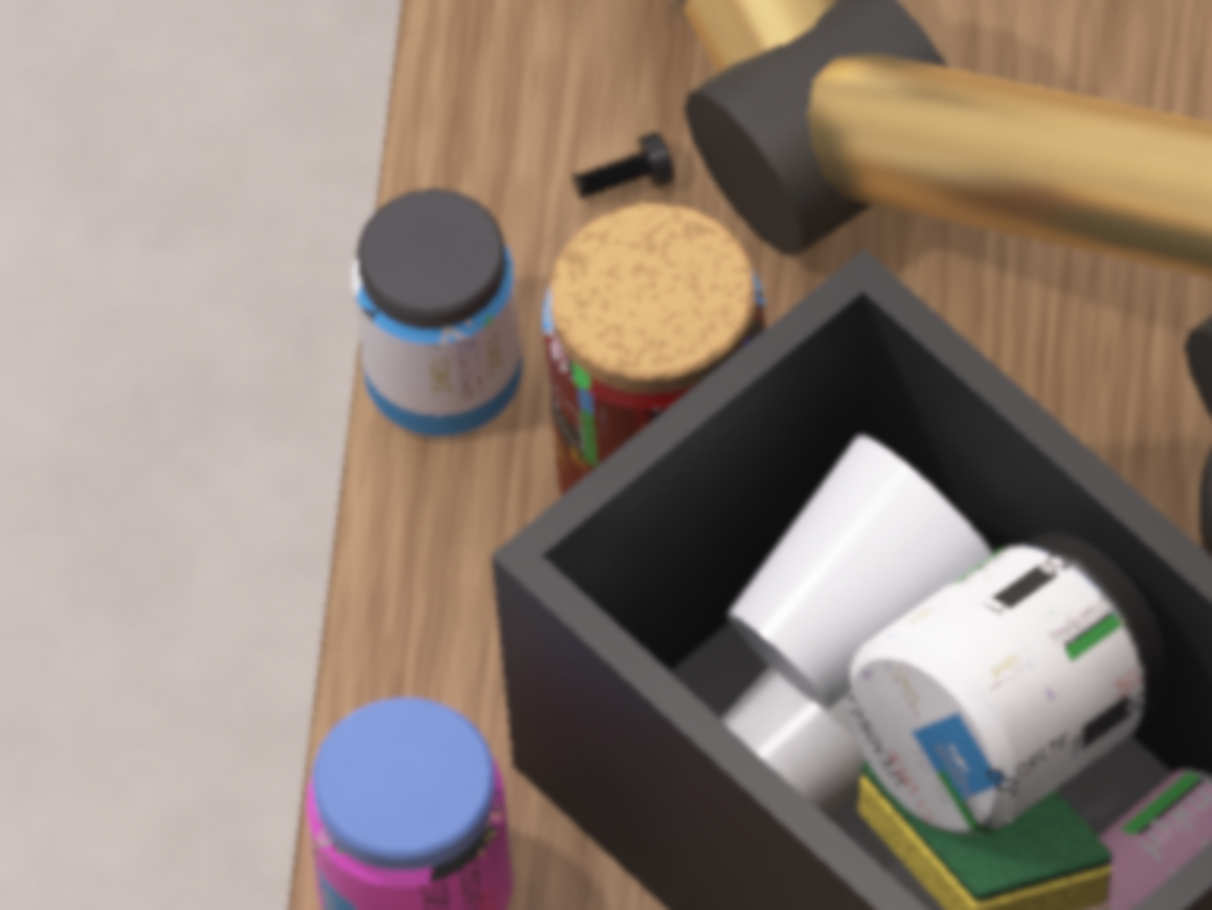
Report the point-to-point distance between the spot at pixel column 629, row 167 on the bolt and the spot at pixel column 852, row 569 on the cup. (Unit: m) Approximately 0.3 m.
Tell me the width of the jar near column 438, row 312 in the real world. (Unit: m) About 0.06 m.
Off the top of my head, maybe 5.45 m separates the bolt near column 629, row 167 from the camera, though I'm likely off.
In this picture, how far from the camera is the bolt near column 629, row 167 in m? 4.99 m or so.
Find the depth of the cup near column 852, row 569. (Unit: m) The camera is 4.75 m from the cup near column 852, row 569.
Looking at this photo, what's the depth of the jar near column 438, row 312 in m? It's 4.86 m away.
